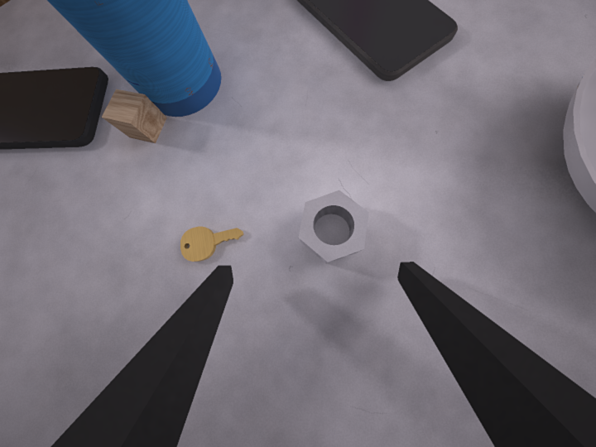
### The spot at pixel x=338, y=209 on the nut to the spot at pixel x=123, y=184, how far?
Around 6.6 inches.

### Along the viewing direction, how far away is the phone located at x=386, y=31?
Its depth is about 6.8 inches.

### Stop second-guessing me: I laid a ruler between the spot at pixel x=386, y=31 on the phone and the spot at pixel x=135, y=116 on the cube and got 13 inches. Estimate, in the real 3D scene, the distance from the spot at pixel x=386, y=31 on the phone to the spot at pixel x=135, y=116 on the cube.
It's 13 inches.

